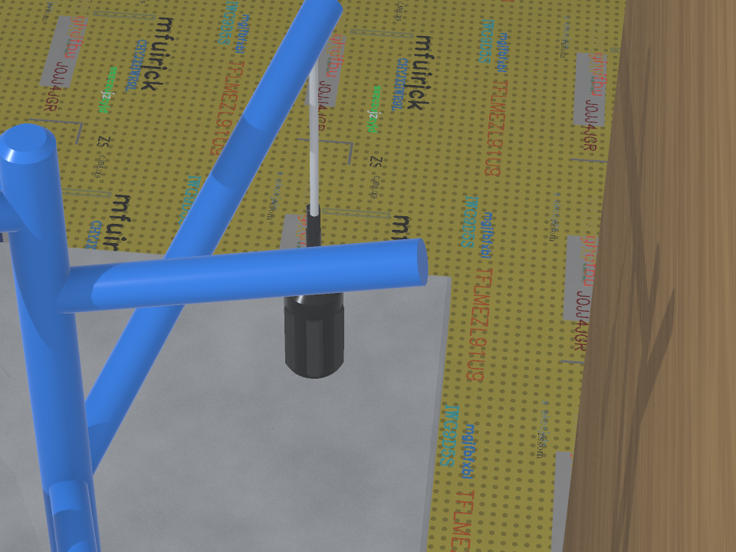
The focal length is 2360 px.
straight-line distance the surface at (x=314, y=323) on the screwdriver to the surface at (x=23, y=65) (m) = 1.904
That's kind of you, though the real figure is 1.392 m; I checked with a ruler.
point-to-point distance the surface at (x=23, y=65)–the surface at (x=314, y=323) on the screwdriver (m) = 1.392
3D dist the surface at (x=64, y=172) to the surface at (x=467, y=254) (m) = 0.321
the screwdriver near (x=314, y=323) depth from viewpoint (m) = 0.562
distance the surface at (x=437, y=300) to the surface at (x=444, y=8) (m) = 1.18
